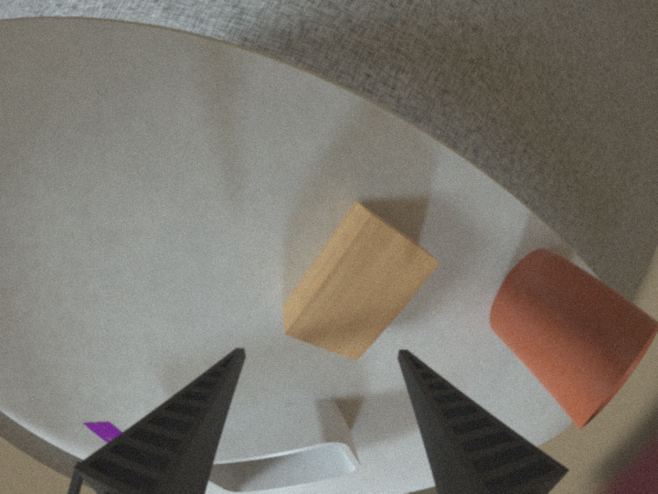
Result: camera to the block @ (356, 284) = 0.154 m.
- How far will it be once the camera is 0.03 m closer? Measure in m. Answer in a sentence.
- That comes to 0.124 m.
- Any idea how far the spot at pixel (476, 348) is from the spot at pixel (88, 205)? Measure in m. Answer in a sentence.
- I get 0.361 m.
